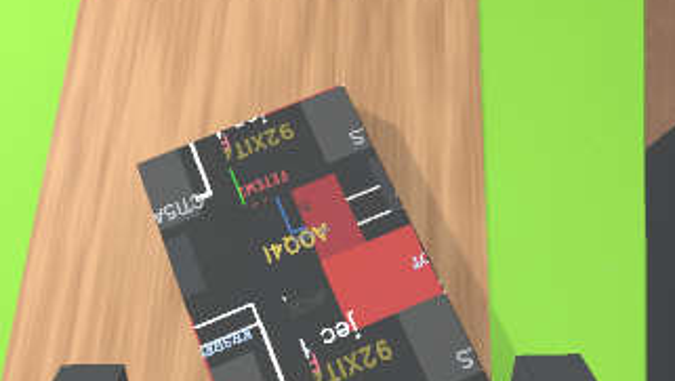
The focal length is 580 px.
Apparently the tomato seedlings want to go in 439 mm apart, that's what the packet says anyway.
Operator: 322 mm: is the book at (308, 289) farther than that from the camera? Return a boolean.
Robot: false
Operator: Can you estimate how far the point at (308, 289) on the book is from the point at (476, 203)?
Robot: Just about 103 mm.
